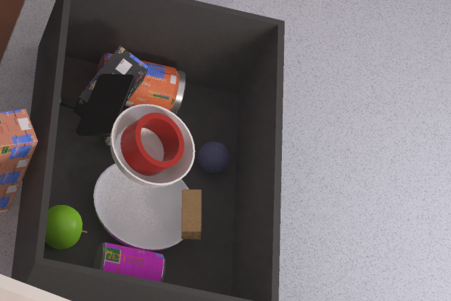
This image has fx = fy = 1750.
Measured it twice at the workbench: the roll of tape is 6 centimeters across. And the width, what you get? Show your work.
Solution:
Physical size: about 6.0 cm (as stated)
There's nothing to calculate: the width is 6.0 cm.
